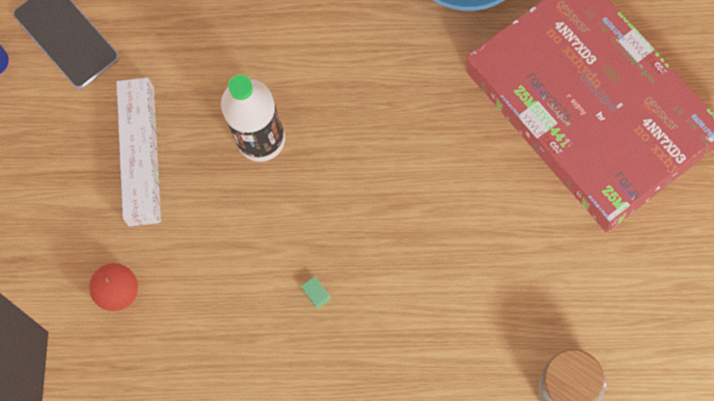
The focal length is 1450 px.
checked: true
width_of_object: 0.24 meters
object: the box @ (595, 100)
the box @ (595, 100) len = 0.35 meters.
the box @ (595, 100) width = 0.24 meters.
